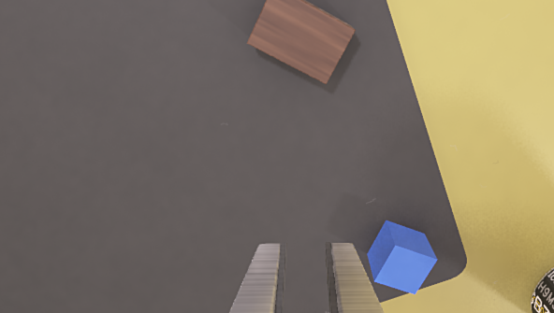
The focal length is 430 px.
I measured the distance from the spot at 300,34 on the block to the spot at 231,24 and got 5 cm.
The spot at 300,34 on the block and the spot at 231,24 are 5 cm apart.
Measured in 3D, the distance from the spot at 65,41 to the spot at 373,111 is 20.6 cm.
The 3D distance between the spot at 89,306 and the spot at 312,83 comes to 26.7 cm.
